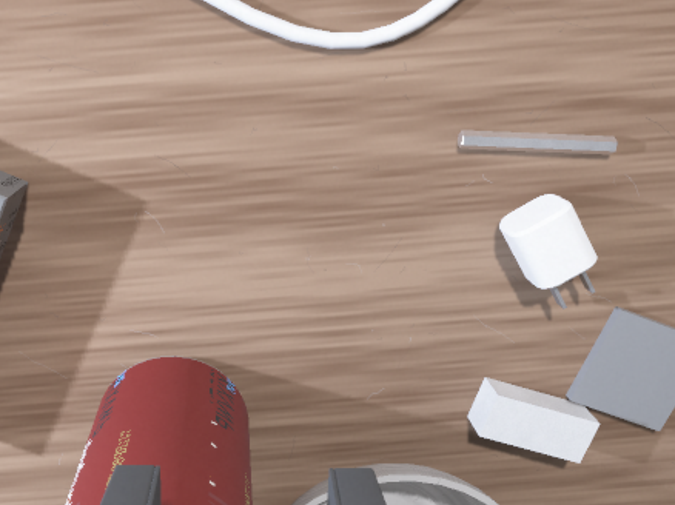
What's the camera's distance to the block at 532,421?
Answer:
approximately 31.8 cm
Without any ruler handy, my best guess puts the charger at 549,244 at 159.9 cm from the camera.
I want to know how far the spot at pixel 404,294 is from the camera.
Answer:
approximately 31 cm
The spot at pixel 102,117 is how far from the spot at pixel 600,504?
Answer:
approximately 28.7 cm
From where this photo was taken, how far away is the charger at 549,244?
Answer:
approximately 28.5 cm
